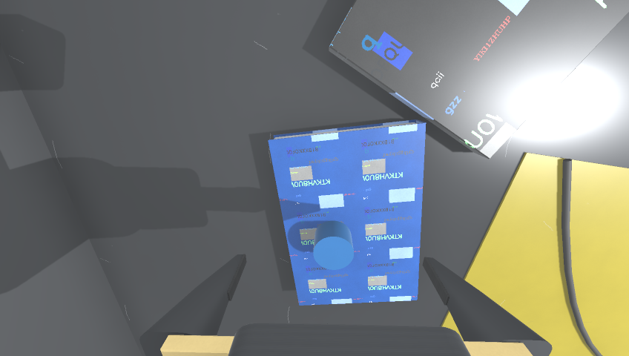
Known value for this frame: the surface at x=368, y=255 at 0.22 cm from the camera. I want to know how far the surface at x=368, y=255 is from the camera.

That 0.22 cm doesn't fit this picture. I'd estimate 0.223 meters.

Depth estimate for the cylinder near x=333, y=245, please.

0.192 meters

